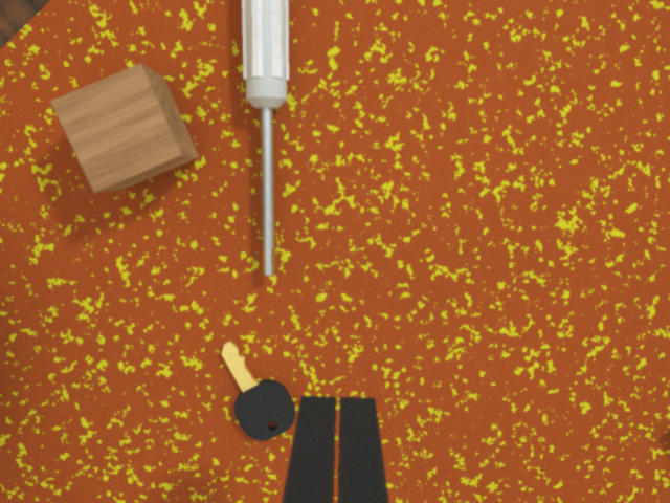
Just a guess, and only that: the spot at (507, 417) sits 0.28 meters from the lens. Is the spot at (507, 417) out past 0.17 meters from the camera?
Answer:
yep
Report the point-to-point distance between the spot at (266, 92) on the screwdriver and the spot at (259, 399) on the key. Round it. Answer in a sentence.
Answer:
They're about 0.12 meters apart.
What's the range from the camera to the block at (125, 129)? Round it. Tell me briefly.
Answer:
0.19 meters.
